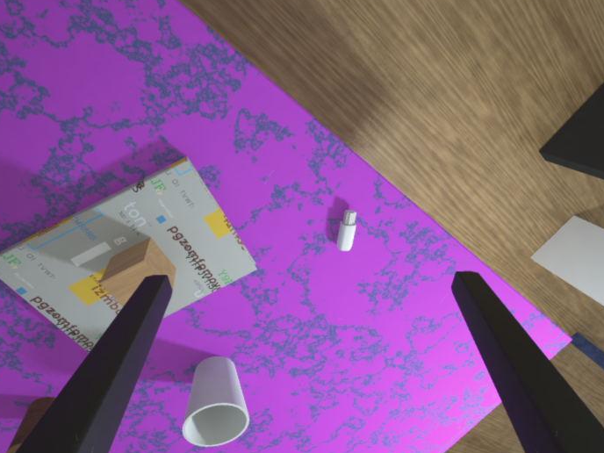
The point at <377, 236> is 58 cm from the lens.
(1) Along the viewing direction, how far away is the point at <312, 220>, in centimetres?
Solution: 53.6 centimetres
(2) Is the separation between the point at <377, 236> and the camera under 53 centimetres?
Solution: no
